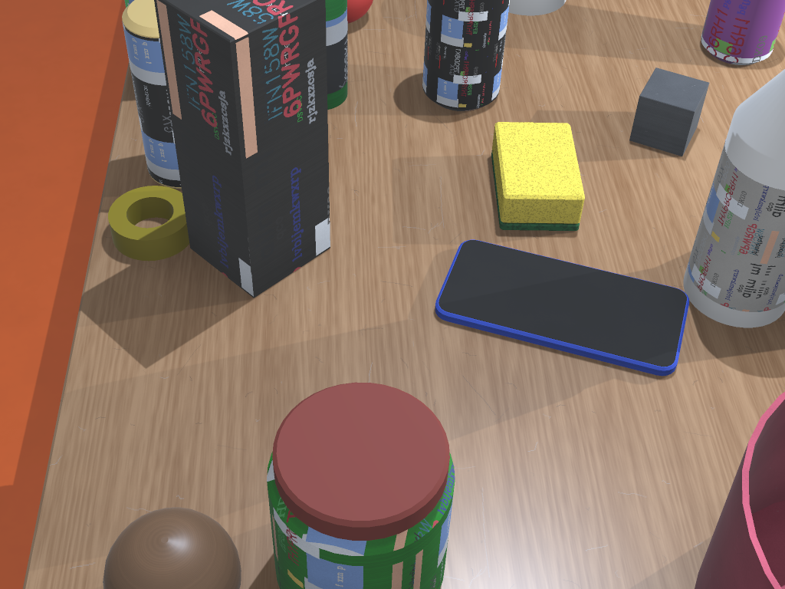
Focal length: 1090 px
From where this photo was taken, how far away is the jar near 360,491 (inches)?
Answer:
Approximately 19.2 in
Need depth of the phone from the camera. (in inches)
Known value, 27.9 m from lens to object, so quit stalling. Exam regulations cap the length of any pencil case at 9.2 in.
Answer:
That 27.9 m doesn't fit this picture. I'd estimate 27.9 in.
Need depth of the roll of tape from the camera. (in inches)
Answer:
Approximately 28.7 in
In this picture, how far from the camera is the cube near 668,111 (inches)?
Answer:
Approximately 32.1 in
